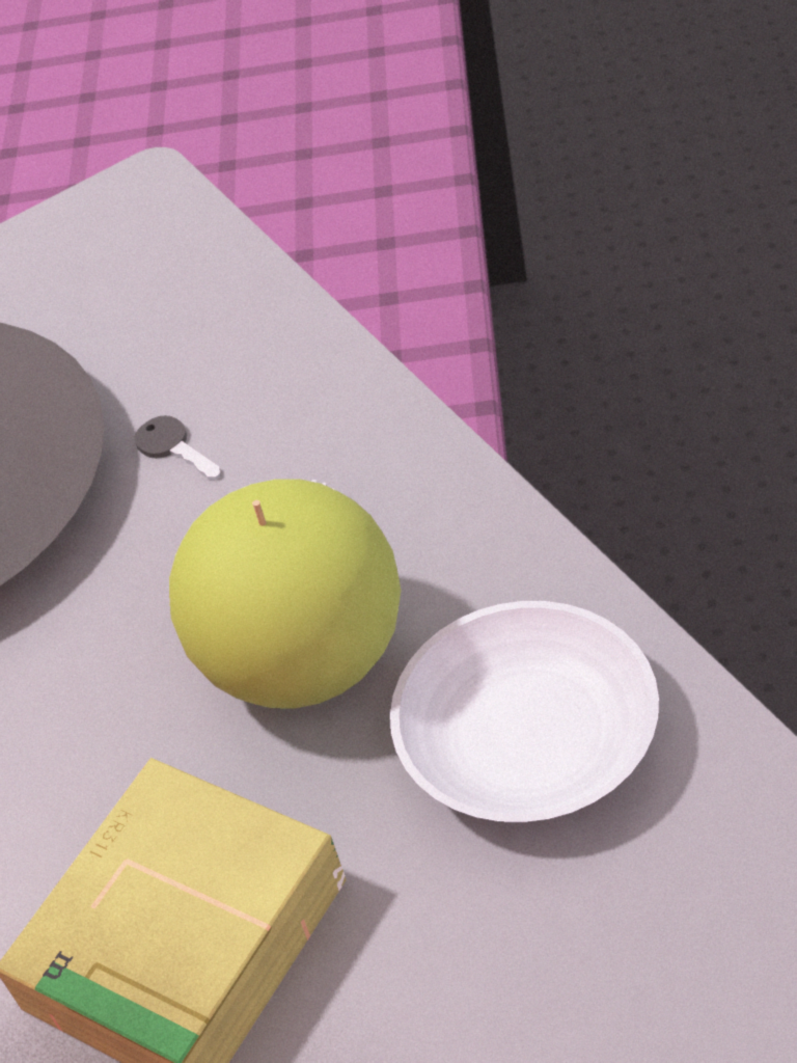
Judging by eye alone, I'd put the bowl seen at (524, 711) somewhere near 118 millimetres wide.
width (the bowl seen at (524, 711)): 89 millimetres
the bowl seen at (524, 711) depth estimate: 629 millimetres
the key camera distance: 744 millimetres
